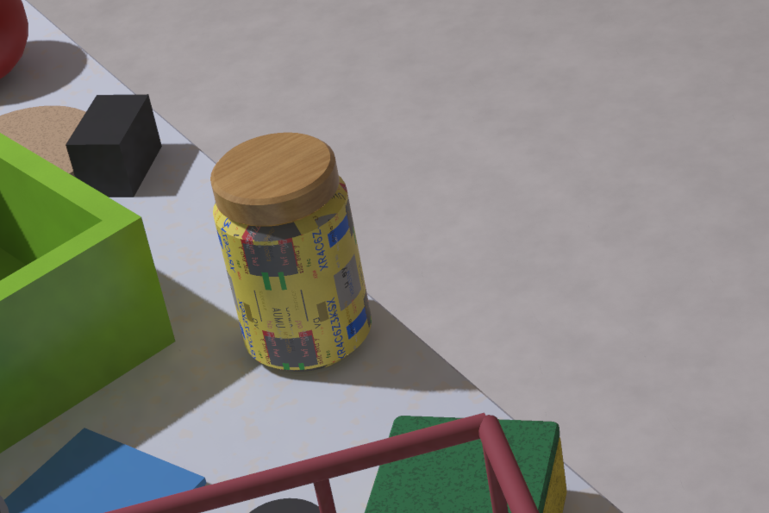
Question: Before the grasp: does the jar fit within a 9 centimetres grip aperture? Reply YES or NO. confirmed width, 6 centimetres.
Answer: YES

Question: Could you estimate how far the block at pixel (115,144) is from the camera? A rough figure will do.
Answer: 99 centimetres

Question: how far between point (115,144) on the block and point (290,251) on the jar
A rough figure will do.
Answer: 21 centimetres

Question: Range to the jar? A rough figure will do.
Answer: 82 centimetres

